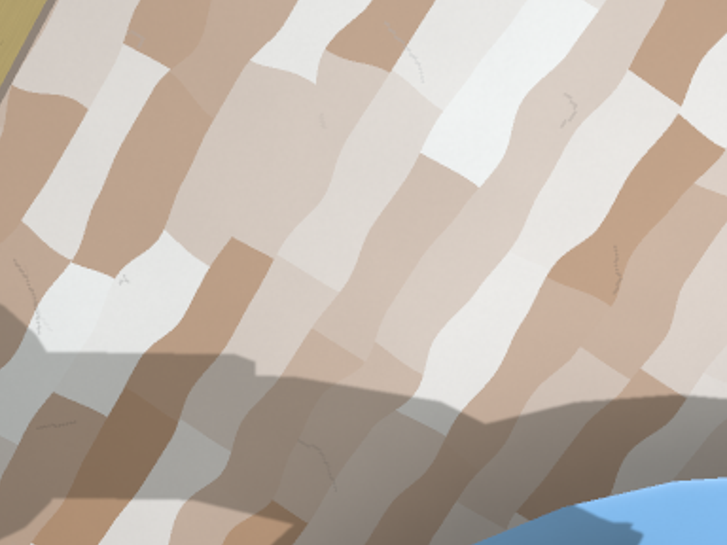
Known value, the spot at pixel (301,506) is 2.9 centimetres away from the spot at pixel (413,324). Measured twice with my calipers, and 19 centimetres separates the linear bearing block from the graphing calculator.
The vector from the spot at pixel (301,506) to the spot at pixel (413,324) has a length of 2.9 centimetres.
